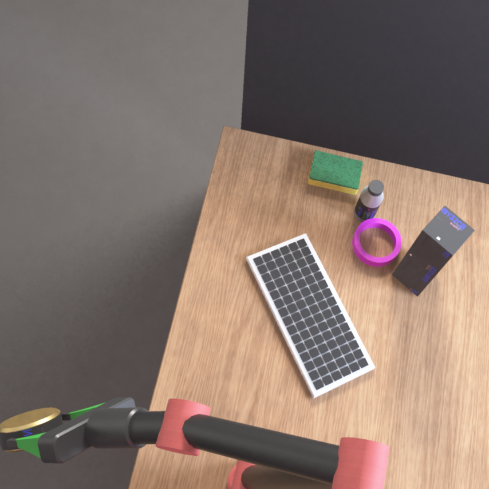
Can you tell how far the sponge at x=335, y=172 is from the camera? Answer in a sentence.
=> Its depth is about 1417 millimeters.
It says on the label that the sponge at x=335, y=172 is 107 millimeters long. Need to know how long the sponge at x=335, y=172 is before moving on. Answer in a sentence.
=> It's 107 millimeters long.
